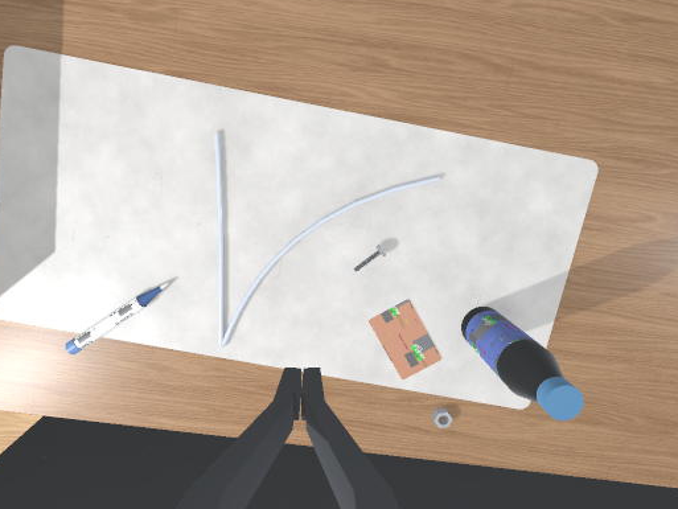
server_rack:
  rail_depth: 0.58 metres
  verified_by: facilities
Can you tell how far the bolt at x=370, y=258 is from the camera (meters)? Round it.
0.44 metres.
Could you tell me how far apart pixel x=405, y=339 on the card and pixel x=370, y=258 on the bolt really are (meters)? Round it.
0.11 metres.
